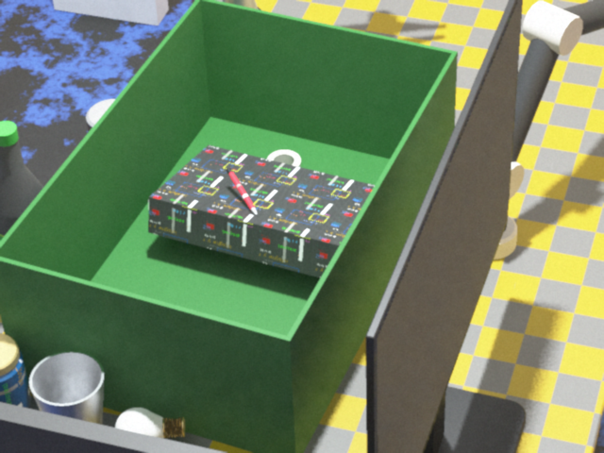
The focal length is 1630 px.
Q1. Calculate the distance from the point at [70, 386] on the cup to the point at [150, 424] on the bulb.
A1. 0.12m

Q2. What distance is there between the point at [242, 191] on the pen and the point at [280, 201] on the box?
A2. 0.06m

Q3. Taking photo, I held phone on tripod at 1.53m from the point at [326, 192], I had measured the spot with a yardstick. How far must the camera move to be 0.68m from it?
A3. 0.85m

